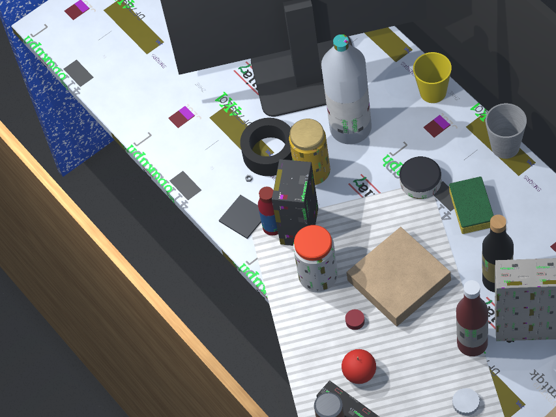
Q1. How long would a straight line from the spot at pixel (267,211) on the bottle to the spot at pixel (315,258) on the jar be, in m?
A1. 0.17 m

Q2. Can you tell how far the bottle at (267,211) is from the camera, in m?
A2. 3.73 m

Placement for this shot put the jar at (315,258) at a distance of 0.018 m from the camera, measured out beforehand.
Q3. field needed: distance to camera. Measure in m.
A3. Roughly 3.62 m. The 0.018 m figure must have the wrong number or unit.

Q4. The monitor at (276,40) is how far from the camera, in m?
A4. 3.86 m

